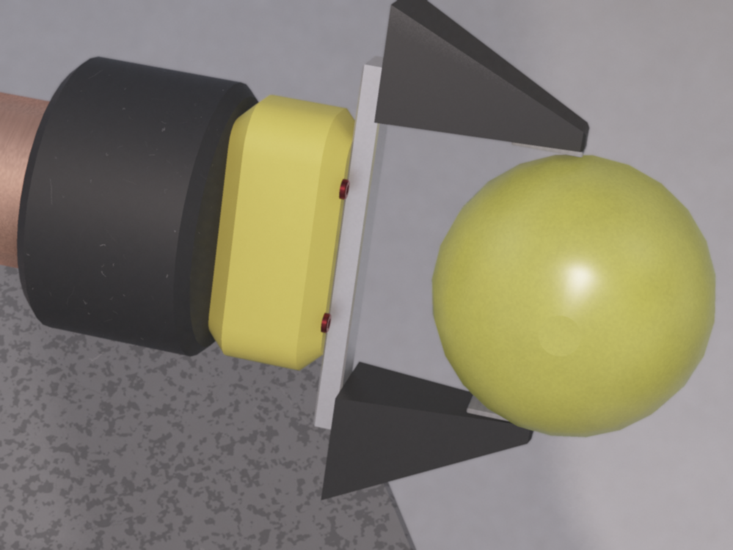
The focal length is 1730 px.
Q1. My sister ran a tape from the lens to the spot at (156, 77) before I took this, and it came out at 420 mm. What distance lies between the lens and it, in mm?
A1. That's given as 420 mm.

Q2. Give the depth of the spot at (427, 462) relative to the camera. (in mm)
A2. 430 mm from the camera.

